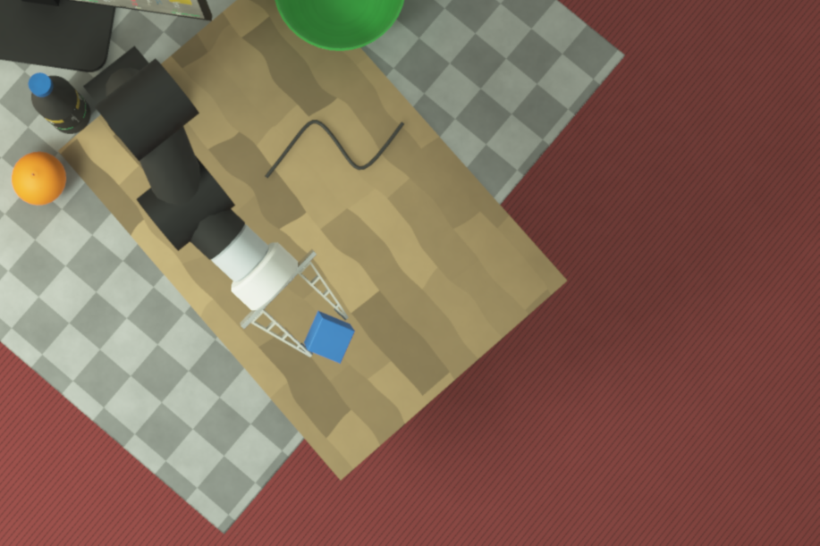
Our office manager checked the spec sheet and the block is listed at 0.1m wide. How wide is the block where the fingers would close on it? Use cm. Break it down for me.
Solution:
Real size ≈ 10.0 cm (as stated)
Answer: 10.0 cm
